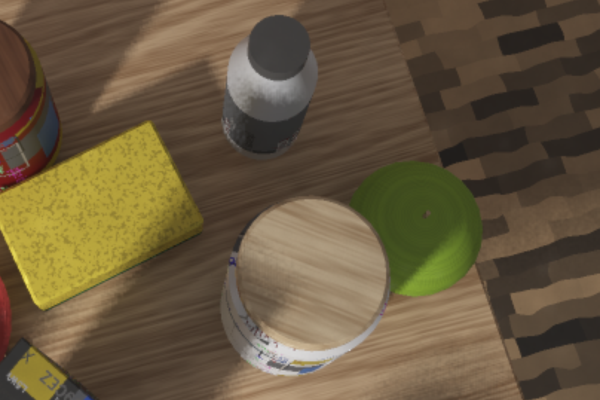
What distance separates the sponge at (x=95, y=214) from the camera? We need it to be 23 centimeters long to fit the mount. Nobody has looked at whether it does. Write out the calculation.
Physical span: about 10.4 cm
Edge pixels: (13, 256), (179, 173)
Span in the image = sqrt((179 - 13)^2 + (256 - 173)^2) = 186 px
Focal length: about 1230 px
Depth = focal length * physical span / span in the image = 1230 * 10.4 / 186 = 68.8 cm
